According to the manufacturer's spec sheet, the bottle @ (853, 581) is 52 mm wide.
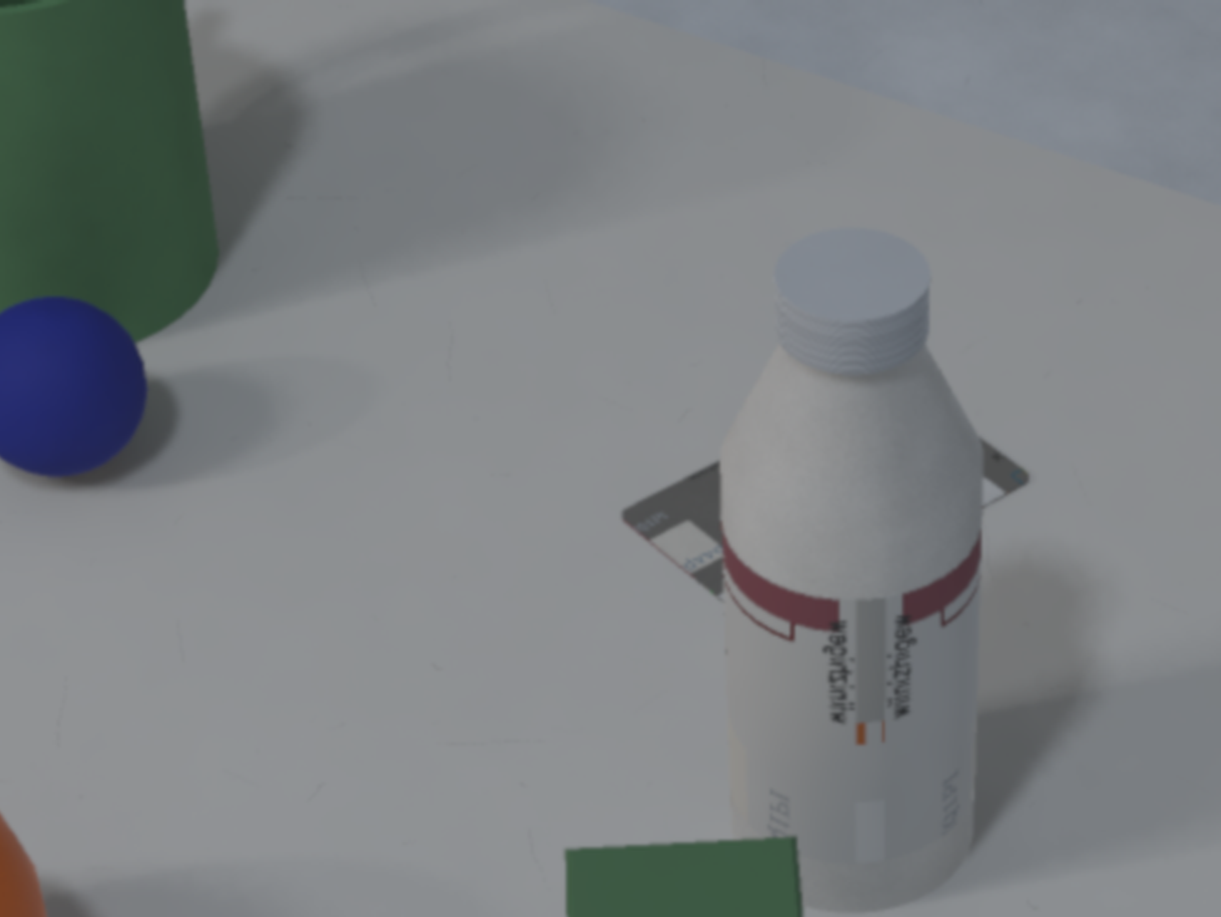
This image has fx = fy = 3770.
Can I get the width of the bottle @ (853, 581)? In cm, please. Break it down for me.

Real size = 5.2 cm, as given
Answer: 5.2 cm
